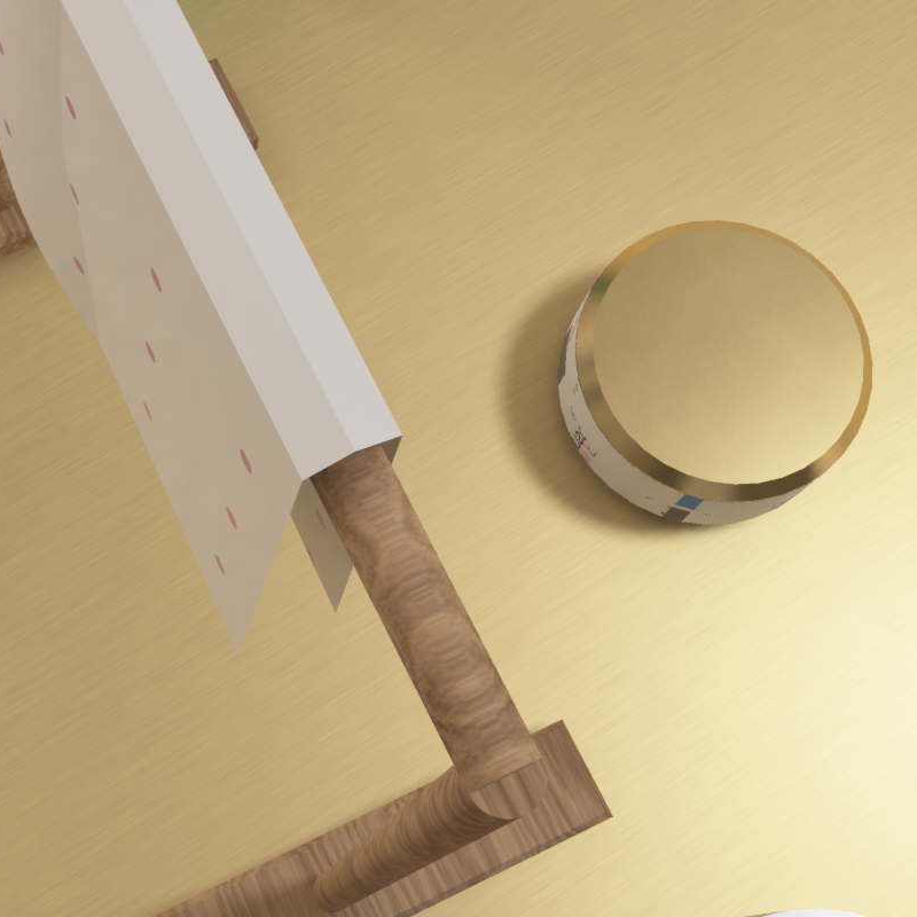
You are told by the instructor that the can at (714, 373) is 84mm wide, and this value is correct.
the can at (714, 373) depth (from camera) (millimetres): 529
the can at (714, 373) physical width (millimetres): 84
